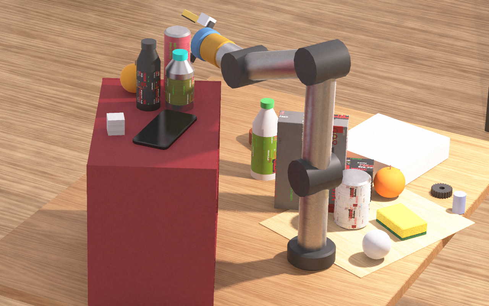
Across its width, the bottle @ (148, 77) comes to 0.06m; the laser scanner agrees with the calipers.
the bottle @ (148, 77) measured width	0.06m.
